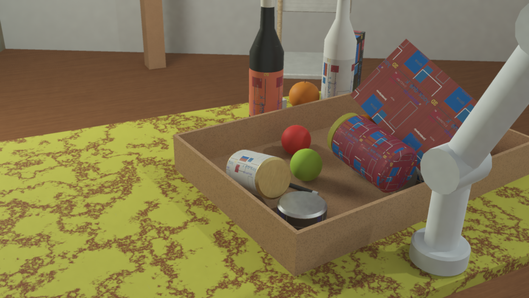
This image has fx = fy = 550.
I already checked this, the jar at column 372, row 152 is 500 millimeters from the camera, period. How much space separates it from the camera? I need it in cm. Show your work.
Distance ≈ 50.0 cm (from the question)
So the depth is 50.0 cm.
